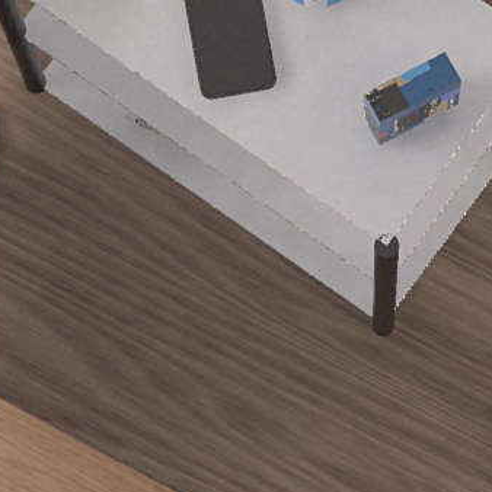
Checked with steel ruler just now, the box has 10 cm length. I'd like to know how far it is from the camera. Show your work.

Real size ≈ 10.0 cm (given)
Opposite edges: (365, 122), (457, 74)
Size in pixels = √((457 - 365)² + (122 - 74)²) = 104 px
Focal length ≈ 2490 px
Depth = focal length × real size / size in pixels = 2490 × 10.0 / 104 = 239.4 cm
